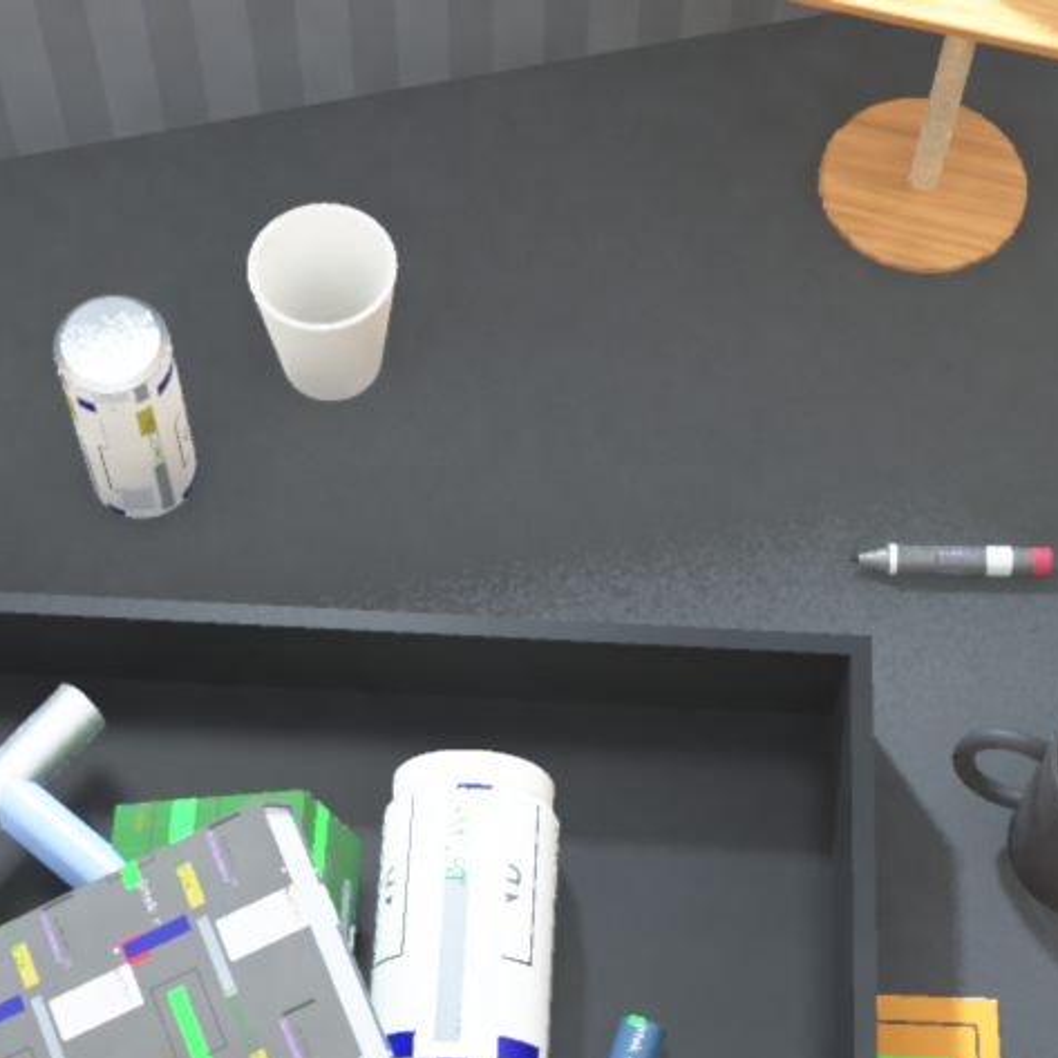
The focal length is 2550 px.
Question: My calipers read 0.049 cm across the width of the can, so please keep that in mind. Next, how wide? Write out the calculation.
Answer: 0.049 cm can't be right, so I'll go by the picture.
Depth ≈ 119.5 cm
Edge pixels: (74, 422), (179, 391)
Span in pixels = √((179 − 74)² + (422 − 391)²) = 109 px
Real span = depth × span in pixels / focal length = 119.5 × 109 / 2550 = 5.1 cm
